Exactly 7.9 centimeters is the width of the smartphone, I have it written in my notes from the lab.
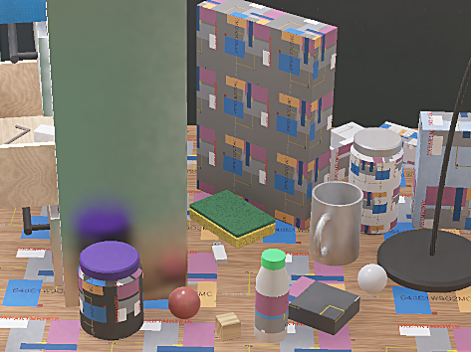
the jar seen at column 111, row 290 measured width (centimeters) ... 8
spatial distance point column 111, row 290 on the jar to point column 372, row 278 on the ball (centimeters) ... 36
